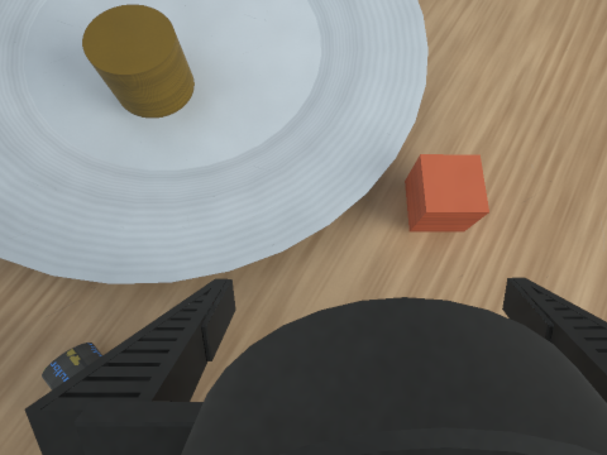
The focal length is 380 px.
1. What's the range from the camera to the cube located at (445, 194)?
6 inches
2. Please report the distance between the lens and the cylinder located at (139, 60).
6.5 inches
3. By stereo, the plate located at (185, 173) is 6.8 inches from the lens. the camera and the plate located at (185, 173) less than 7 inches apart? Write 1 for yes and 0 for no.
1
